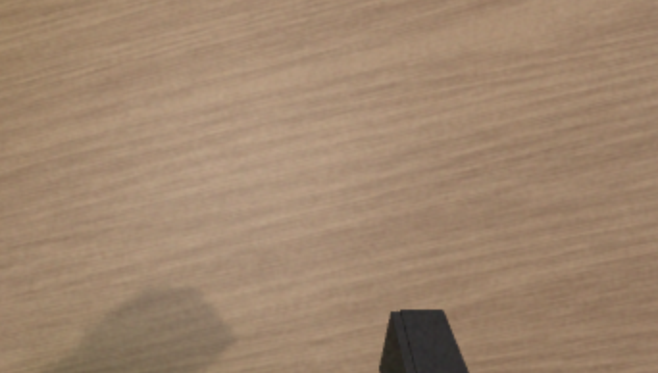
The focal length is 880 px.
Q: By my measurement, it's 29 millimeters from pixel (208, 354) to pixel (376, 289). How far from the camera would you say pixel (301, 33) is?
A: 139 millimeters
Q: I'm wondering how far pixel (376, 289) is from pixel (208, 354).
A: 29 millimeters
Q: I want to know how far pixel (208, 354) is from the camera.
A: 144 millimeters
